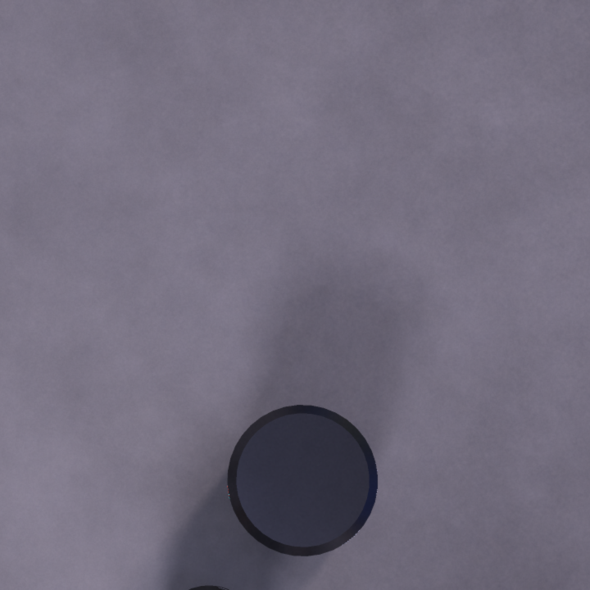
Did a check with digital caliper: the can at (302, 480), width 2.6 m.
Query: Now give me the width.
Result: That 2.6 m doesn't fit this picture. I'd estimate 2.6 inches.
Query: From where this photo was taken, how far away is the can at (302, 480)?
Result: 27.9 inches
